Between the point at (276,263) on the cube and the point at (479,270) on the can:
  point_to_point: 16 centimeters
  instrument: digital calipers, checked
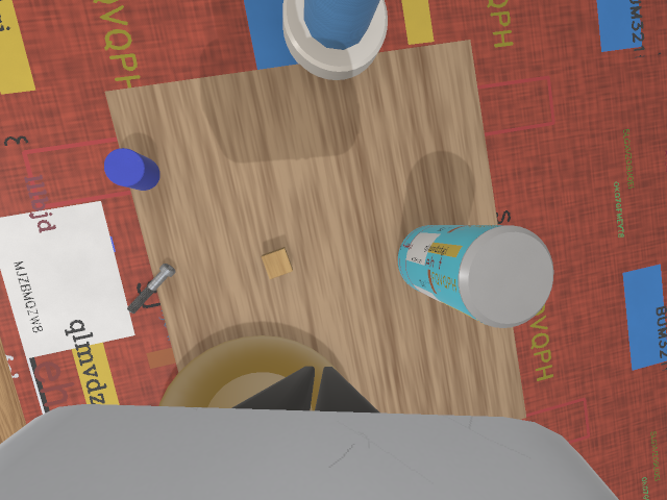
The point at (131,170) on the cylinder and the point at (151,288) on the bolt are 9.7 centimeters apart.
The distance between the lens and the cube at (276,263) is 28.4 centimeters.
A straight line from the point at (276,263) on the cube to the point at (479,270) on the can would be 16 centimeters long.
